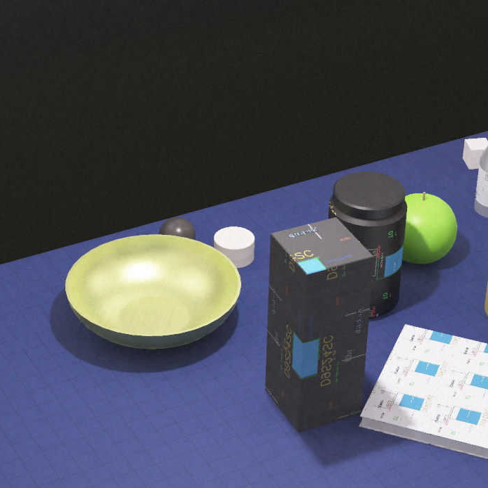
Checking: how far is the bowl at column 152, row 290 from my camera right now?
approx. 1.74 m
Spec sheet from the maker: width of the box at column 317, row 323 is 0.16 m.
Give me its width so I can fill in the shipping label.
0.16 m
